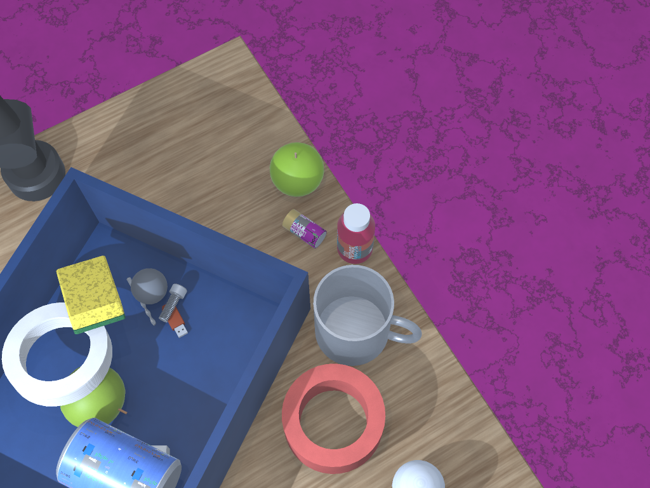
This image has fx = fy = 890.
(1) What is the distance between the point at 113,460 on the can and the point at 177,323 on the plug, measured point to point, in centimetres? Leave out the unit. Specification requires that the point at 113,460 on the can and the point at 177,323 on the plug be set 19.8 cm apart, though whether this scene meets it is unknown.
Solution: 20
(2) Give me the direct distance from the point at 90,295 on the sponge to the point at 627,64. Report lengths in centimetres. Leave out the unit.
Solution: 149
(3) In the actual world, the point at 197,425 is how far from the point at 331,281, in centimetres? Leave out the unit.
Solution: 22.4
